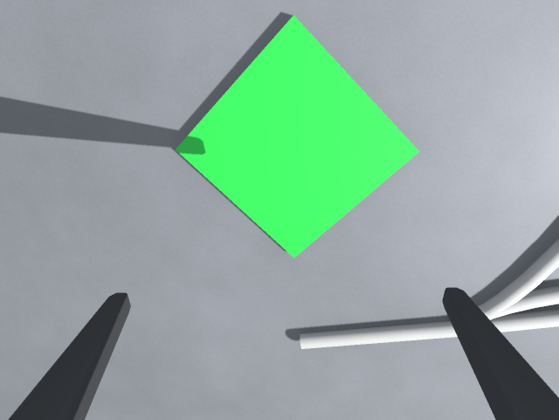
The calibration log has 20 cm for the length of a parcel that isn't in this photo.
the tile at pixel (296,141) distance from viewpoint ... 15 cm
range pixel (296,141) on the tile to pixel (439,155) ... 5 cm
